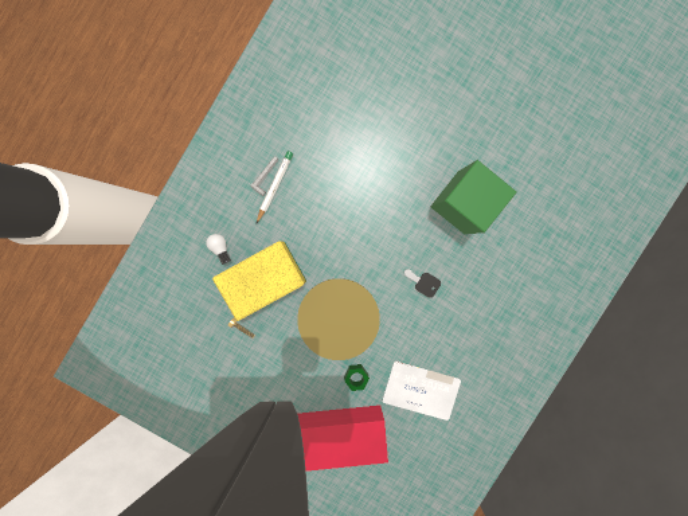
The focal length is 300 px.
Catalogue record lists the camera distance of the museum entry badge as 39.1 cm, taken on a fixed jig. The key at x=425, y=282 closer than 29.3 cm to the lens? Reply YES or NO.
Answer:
NO
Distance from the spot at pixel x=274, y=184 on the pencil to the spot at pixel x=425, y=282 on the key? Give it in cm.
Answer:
21.1 cm or so.
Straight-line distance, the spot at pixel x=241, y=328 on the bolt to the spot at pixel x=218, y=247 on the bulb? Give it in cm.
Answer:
Somewhere around 9.8 cm.
